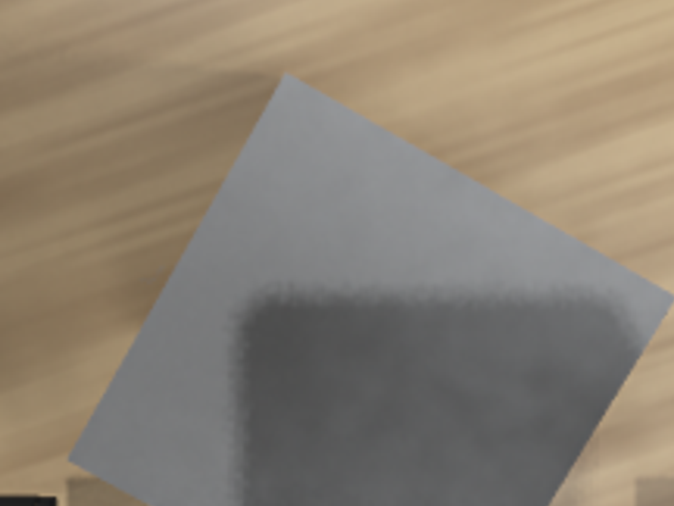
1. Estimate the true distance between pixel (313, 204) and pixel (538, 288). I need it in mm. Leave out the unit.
24
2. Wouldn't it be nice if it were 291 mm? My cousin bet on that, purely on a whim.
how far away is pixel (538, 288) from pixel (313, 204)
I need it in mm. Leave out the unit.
24
